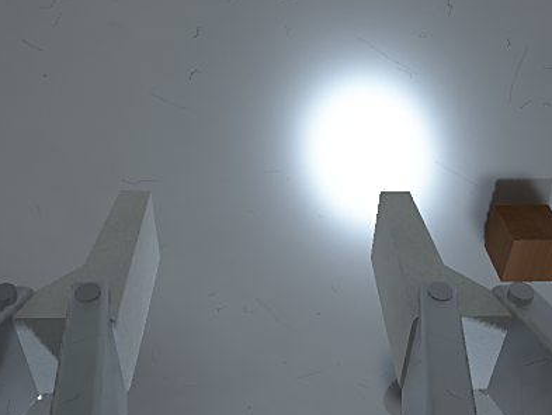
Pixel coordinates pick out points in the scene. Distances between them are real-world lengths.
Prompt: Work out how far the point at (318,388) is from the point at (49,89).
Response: around 25 centimeters

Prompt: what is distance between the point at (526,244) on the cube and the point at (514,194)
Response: around 2.9 centimeters

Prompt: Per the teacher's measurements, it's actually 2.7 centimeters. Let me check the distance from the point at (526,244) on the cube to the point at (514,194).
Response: 2.7 centimeters

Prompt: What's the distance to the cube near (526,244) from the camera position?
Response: around 26 centimeters

